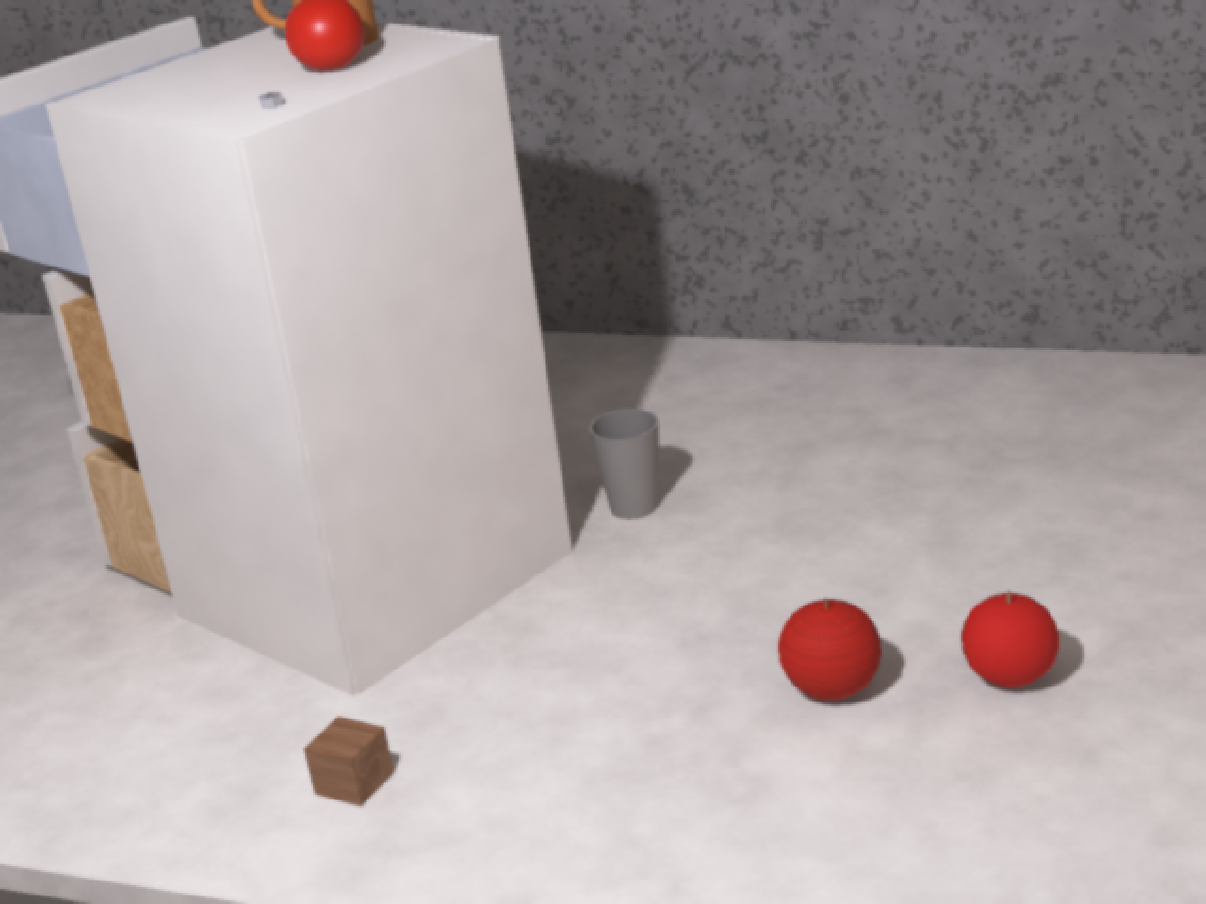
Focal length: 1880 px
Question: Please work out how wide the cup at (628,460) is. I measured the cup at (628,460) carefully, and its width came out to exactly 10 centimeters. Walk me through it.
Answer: True size ≈ 10.0 cm (as stated)
There's nothing to calculate: the width is 10.0 cm.
